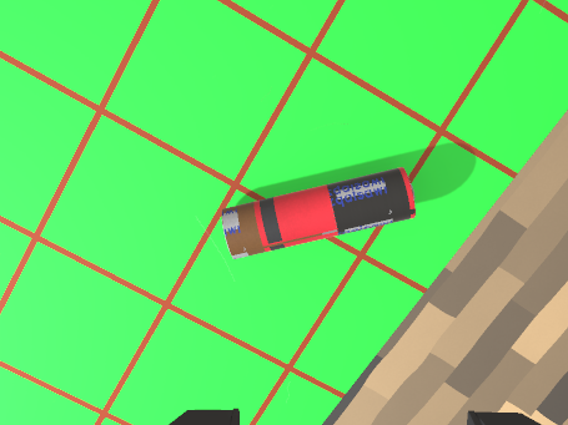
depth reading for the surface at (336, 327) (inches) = 9.4
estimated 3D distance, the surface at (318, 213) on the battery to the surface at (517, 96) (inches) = 3.2
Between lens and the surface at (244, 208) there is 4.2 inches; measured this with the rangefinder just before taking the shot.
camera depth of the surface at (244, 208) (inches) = 4.2
